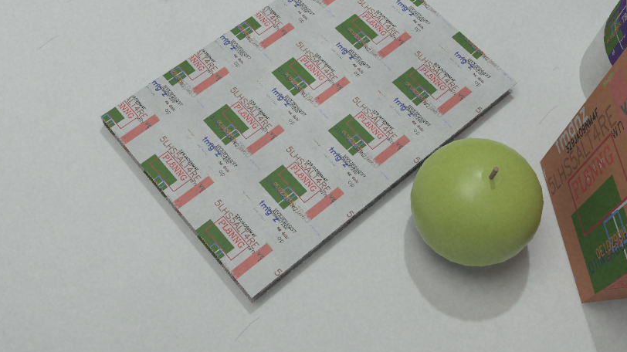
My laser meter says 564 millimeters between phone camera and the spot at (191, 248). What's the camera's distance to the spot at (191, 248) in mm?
564 millimeters
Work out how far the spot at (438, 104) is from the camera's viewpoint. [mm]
About 611 millimeters
